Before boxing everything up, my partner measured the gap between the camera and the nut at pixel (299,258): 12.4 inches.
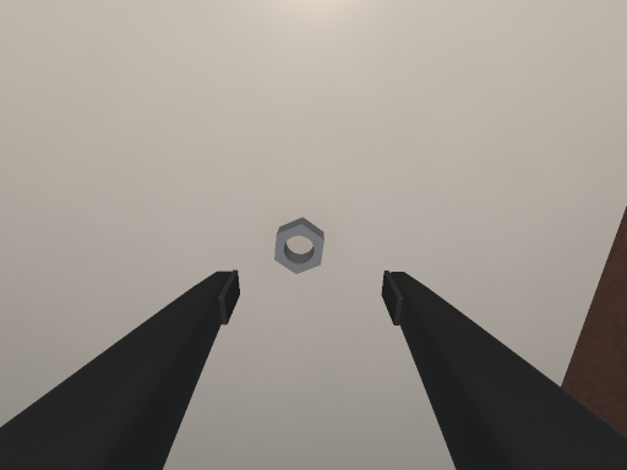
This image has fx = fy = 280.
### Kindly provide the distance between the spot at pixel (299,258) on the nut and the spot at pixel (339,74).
7.5 inches

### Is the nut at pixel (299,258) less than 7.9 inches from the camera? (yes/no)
no

